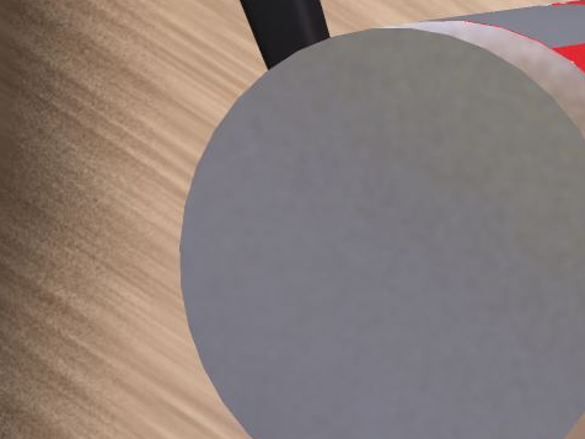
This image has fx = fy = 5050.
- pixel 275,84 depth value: 53.5 cm
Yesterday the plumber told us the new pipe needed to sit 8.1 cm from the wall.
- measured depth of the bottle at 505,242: 52.6 cm
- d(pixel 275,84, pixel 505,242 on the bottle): 3.1 cm
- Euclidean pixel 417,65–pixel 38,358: 30.8 cm
